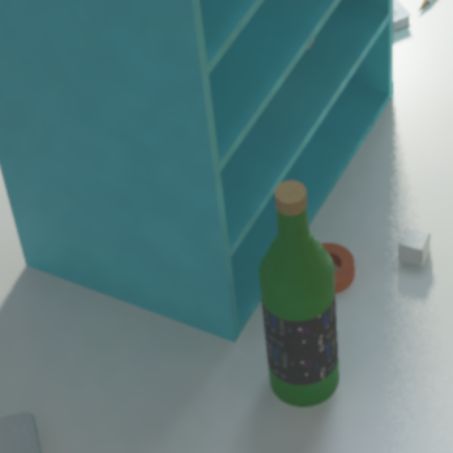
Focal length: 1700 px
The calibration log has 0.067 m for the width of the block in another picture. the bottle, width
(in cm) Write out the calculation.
Distance ~ 170.1 cm
Endpoints: (261, 296), (334, 291)
Apparent size = sqrt((334 - 261)**2 + (296 - 291)**2) = 73 px
True size = distance * apparent size / focal length = 170.1 * 73 / 1700 = 7.3 cm
